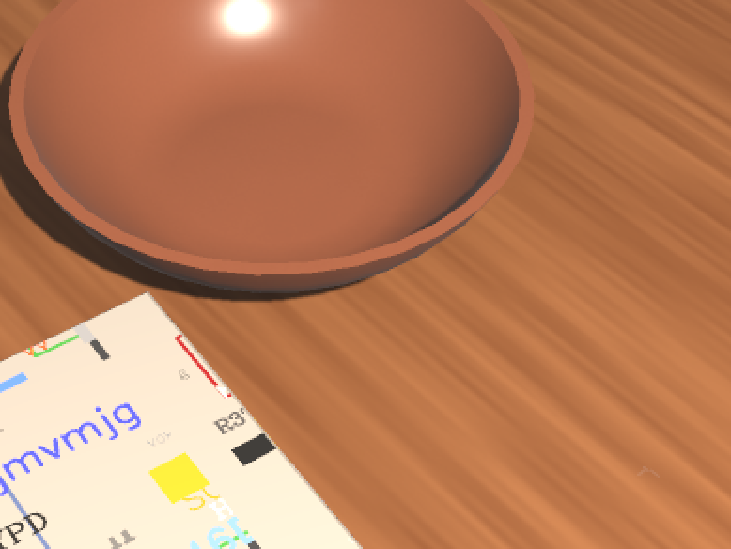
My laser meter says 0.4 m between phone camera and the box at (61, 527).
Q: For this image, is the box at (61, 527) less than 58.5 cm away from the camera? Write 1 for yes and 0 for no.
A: 1
